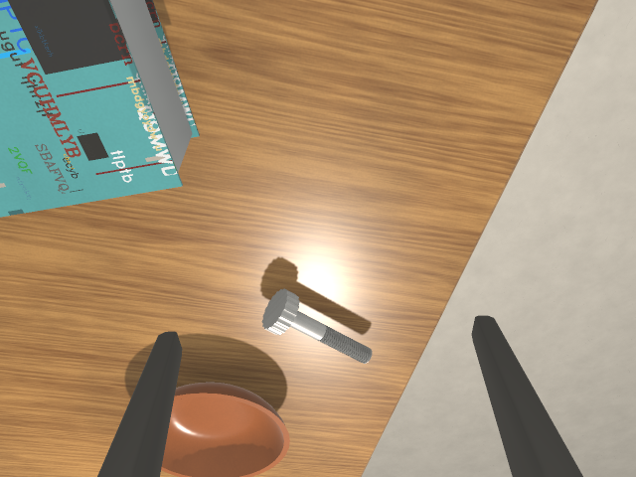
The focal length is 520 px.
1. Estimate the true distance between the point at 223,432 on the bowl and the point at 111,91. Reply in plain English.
21.1 cm
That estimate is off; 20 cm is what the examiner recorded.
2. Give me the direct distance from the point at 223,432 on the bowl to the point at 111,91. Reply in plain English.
20 cm
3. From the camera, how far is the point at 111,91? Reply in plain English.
It's 13.1 cm away.
